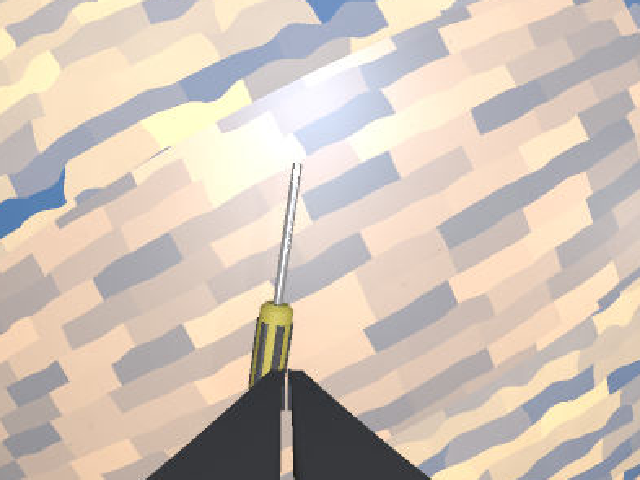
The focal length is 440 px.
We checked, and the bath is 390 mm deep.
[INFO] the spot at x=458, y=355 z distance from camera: 263 mm
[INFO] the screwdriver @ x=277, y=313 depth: 233 mm
